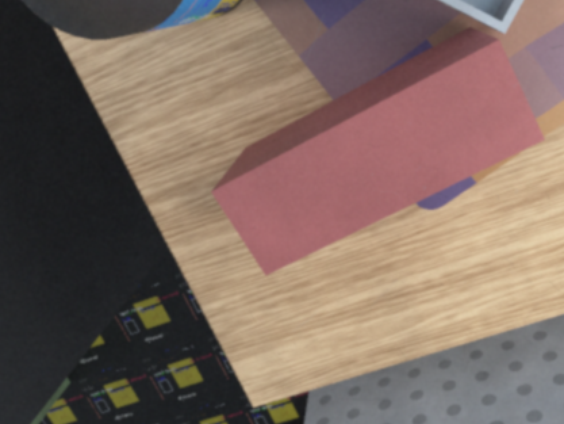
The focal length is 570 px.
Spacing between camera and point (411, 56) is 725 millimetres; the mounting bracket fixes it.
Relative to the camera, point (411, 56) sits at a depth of 725 millimetres.
